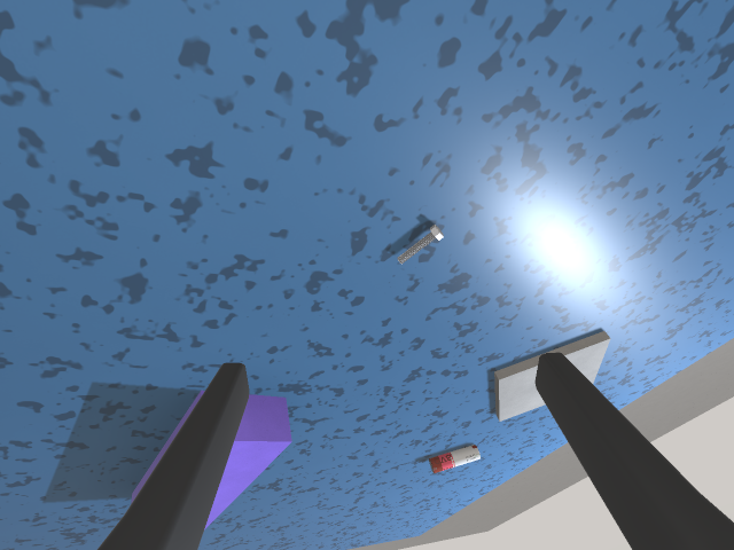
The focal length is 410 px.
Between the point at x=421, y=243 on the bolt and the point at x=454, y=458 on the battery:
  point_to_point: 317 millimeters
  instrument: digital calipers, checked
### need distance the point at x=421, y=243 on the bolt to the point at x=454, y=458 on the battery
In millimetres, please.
317 millimeters

